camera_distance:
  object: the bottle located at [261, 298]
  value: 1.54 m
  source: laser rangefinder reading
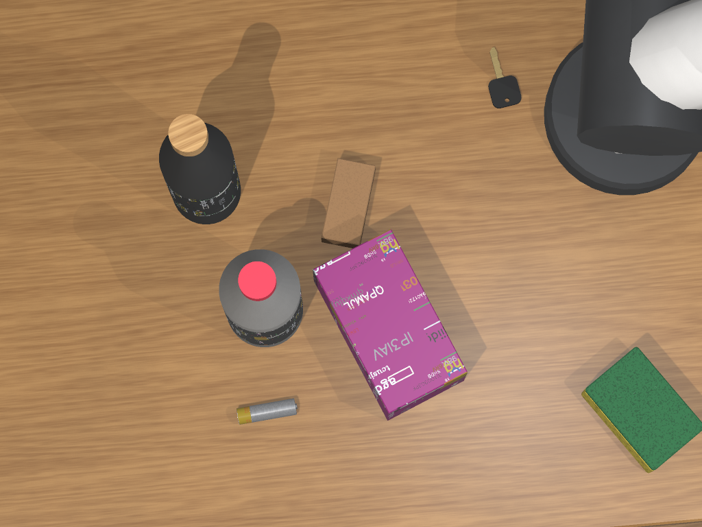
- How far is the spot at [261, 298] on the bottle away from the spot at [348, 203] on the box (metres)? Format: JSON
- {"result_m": 0.16}
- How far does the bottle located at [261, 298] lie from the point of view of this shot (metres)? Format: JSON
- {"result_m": 1.54}
